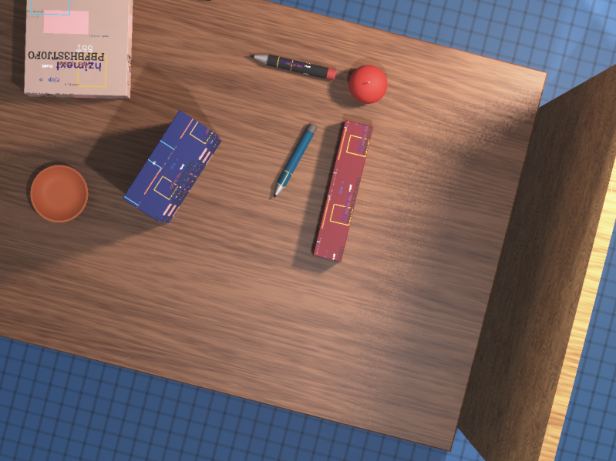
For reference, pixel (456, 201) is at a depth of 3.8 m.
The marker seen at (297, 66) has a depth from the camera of 3.78 m.
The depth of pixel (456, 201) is 3.8 m.
